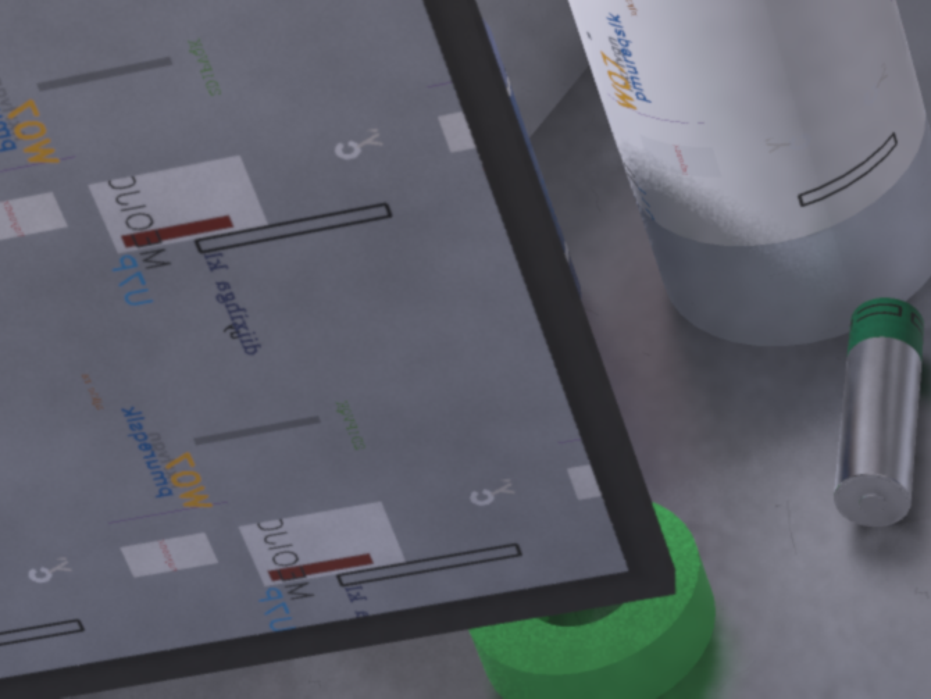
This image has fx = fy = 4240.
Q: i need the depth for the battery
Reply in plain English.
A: The distance between the lens and the battery is 116.4 cm.
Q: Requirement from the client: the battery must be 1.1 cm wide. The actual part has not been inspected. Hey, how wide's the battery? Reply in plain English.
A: The battery measures 2.1 cm across.
